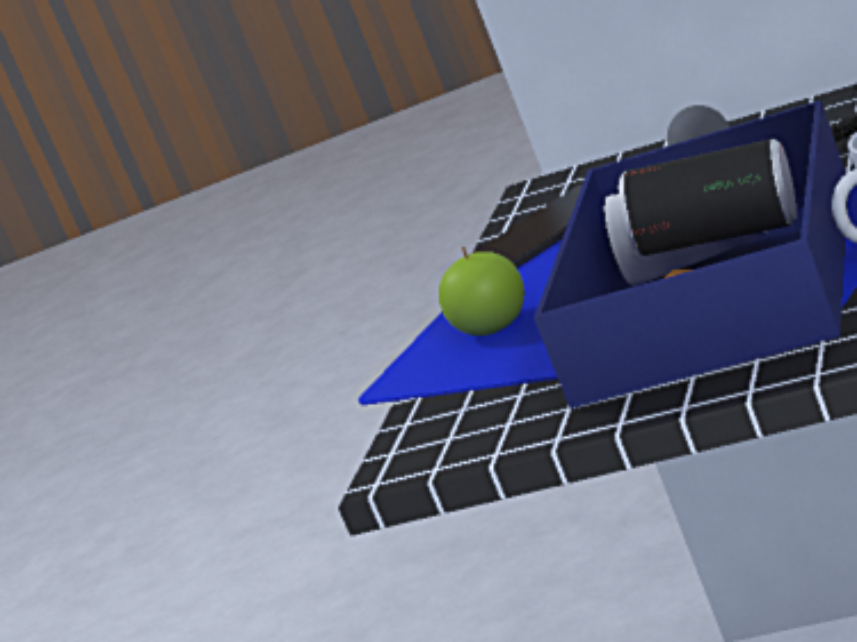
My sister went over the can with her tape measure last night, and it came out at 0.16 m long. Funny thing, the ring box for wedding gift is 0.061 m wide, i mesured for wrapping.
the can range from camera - 2.06 m
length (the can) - 0.16 m
